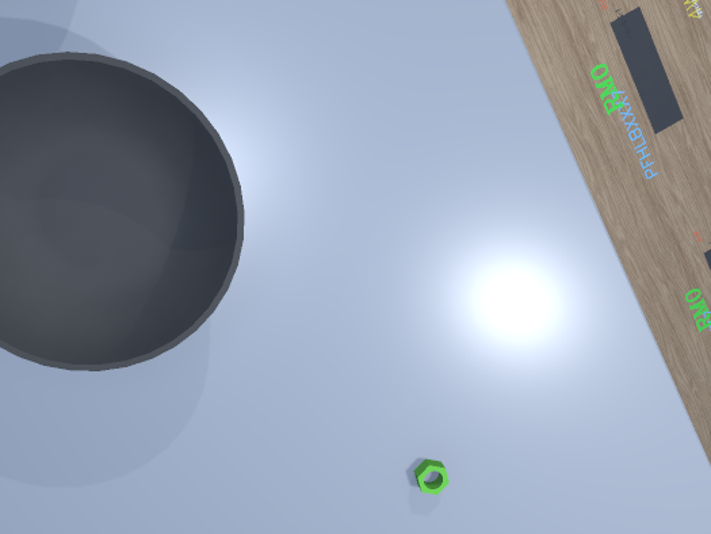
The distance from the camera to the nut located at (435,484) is 37.1 centimetres.
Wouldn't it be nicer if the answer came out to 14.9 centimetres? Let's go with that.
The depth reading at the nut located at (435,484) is 37.1 centimetres.
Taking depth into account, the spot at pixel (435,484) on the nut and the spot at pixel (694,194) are 86.1 centimetres apart.
